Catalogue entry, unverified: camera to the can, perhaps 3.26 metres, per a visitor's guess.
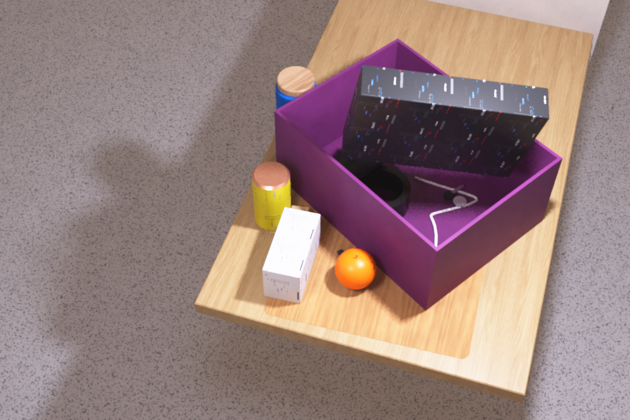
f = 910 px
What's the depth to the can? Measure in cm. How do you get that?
Real span ≈ 6.4 cm
Edges: (253, 196), (290, 195)
Apparent span = √((290 − 253)² + (196 − 195)²) = 37 px
Distance = focal length × real span ÷ apparent span = 910 × 6.4 ÷ 37 = 157.4 cm
